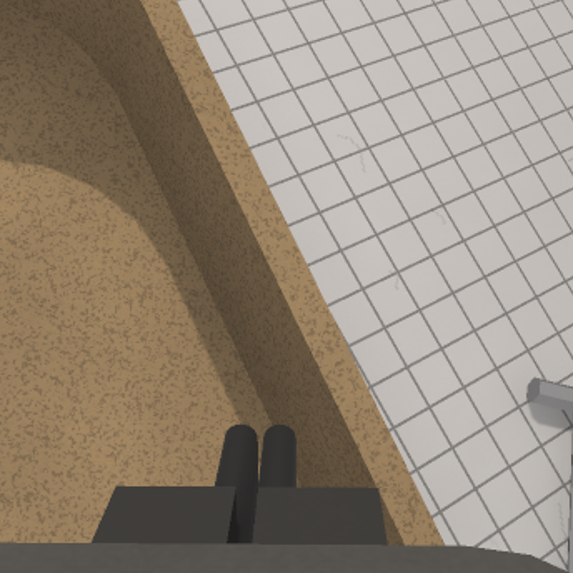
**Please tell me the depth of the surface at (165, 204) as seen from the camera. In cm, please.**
roughly 18.3cm

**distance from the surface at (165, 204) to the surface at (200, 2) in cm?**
roughly 6.5cm

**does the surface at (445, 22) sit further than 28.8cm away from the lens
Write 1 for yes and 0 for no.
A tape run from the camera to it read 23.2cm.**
0

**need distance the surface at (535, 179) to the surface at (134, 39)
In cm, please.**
roughly 12.4cm

